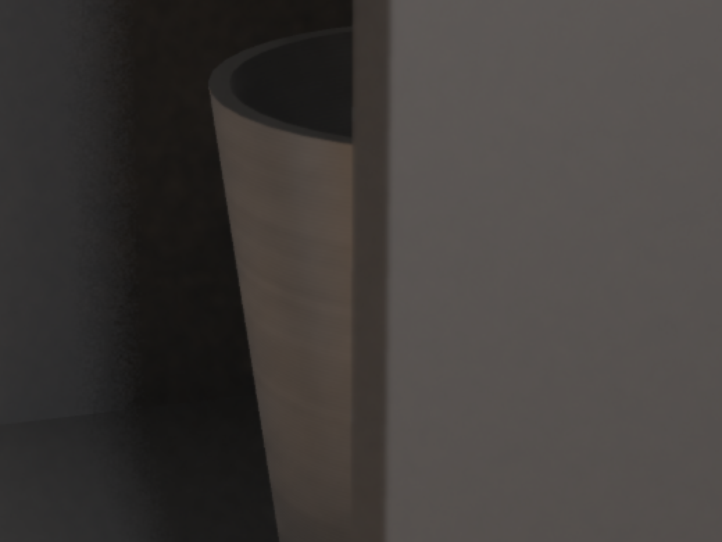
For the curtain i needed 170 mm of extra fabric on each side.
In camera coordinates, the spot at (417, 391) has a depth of 232 mm.
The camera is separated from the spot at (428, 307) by 230 mm.
